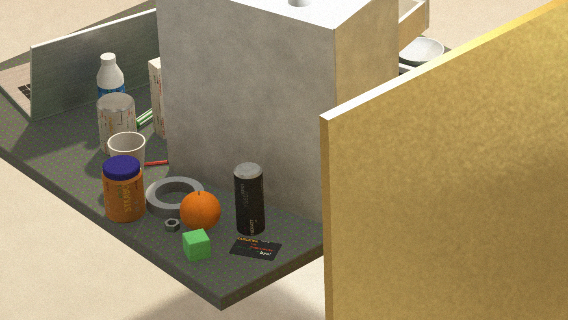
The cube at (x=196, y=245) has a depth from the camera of 3.47 meters.
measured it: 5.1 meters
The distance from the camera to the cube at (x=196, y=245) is 5.1 meters.
